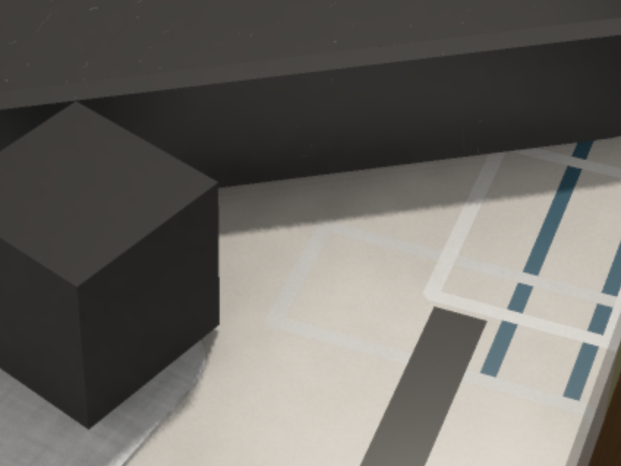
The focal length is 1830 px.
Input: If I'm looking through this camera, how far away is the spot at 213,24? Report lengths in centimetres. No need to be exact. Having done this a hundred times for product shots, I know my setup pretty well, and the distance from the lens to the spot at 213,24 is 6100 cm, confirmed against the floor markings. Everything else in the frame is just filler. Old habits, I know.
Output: That 6100 cm doesn't fit this picture. I'd estimate 50 cm.
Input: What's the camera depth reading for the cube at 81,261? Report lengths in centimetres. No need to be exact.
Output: ~37 cm
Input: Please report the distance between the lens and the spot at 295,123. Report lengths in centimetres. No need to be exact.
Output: ~45 cm
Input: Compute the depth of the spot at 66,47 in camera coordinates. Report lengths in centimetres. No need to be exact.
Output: ~49 cm
